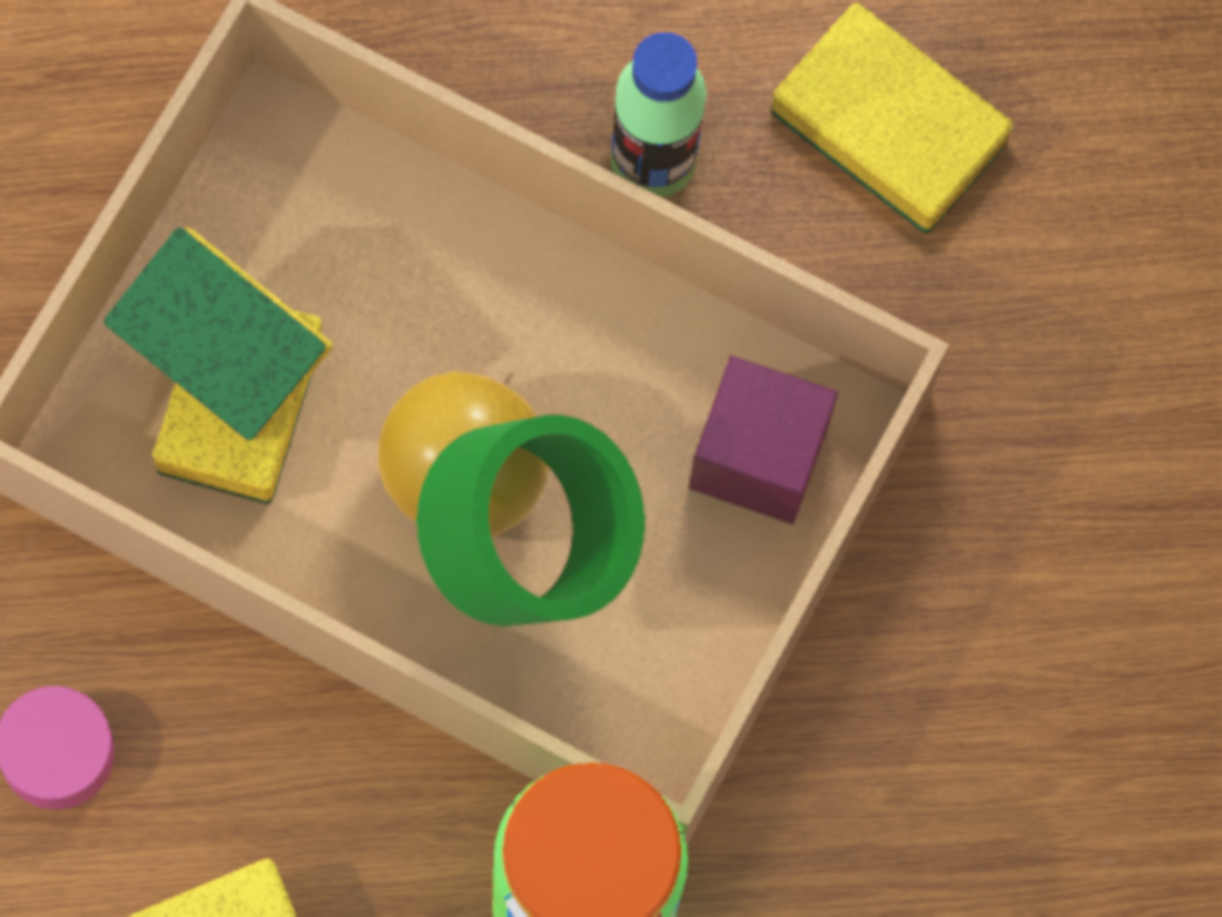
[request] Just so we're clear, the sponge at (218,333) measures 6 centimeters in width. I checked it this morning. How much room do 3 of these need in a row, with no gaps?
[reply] 18 centimeters
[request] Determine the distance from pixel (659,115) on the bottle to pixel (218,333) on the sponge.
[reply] 23 centimeters
